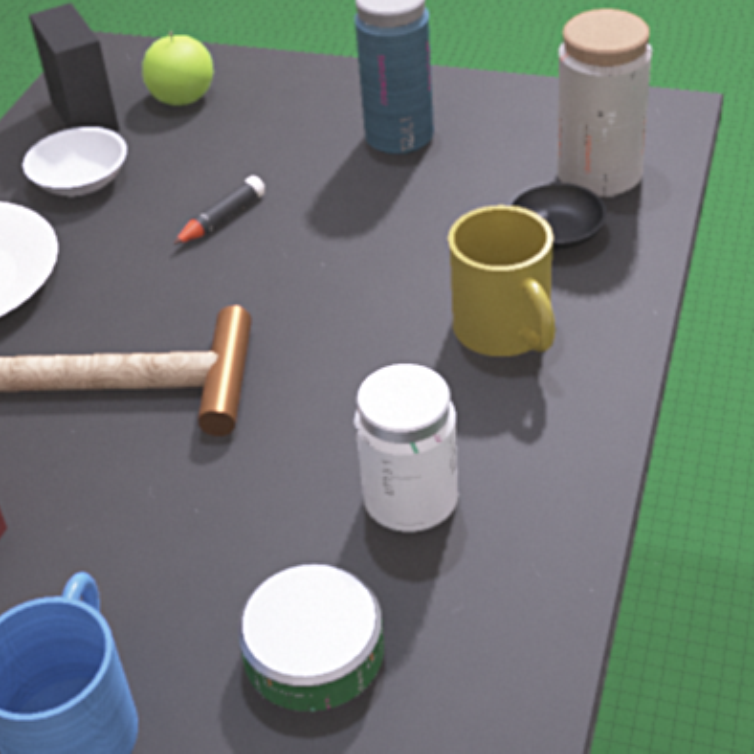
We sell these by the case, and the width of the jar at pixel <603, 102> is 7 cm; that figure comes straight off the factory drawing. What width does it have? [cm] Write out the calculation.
True size = 7.0 cm (your figure)
Answer: 7.0 cm
